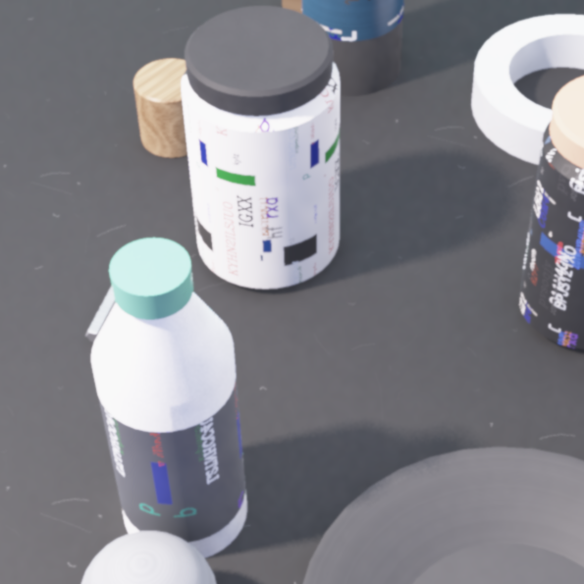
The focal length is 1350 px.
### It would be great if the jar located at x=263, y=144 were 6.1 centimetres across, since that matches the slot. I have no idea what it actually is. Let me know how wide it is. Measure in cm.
7.4

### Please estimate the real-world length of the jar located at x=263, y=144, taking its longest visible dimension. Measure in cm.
14.2

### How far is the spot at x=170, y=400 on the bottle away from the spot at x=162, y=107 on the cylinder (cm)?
28.2

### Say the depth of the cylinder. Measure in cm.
75.3

